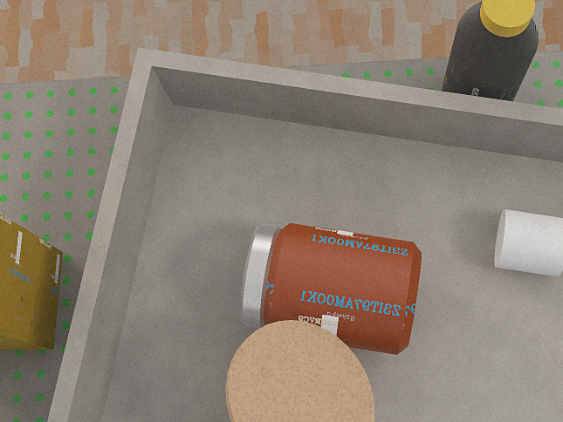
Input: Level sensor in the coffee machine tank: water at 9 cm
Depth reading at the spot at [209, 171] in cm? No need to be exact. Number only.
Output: 65
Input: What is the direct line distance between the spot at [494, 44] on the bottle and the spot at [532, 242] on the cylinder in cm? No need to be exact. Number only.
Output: 14
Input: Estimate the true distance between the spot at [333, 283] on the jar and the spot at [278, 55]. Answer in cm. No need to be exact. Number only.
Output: 116
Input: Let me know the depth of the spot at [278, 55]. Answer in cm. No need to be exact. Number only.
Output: 166
